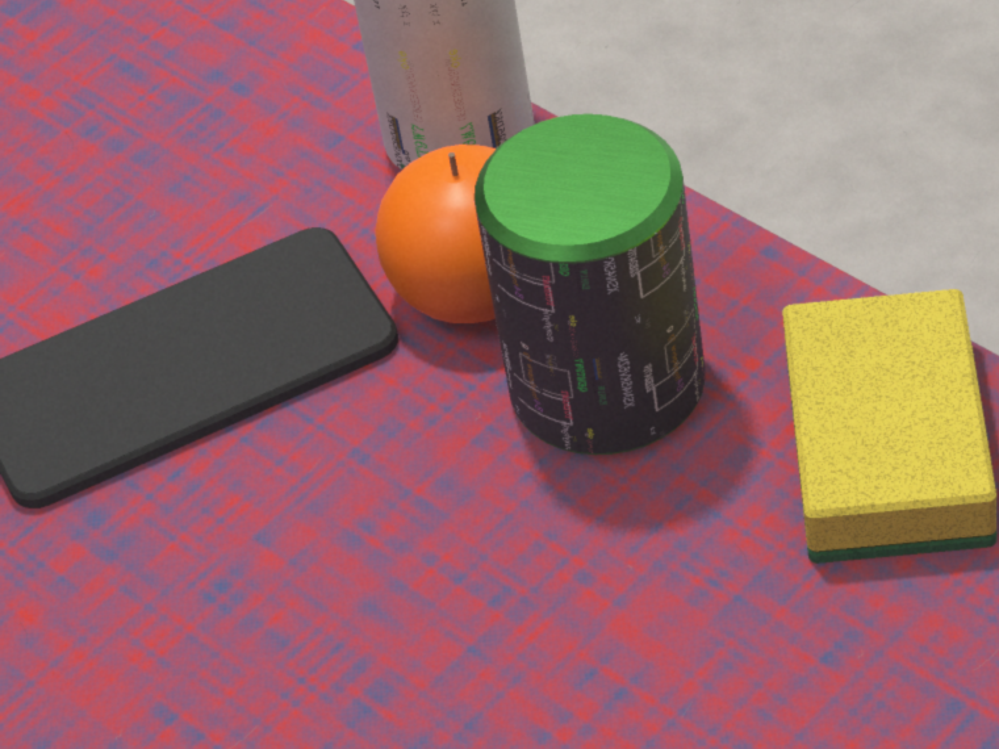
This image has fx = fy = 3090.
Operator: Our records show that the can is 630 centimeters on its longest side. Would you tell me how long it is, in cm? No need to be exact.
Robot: Roughly 13 centimeters. The 630 centimeters figure must have the wrong number or unit.
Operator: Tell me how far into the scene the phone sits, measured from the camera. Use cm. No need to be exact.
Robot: 118 centimeters.
